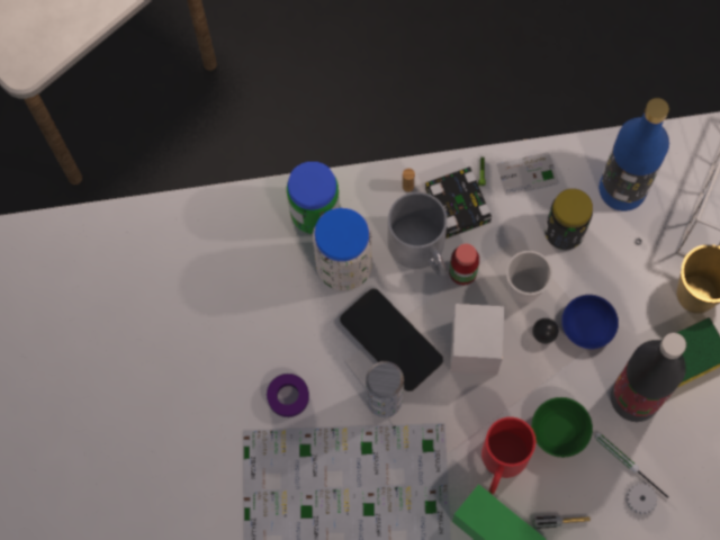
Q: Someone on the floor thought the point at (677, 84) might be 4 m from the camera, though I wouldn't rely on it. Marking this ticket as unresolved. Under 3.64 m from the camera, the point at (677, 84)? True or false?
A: true
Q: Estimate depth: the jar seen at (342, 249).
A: 2.08 m
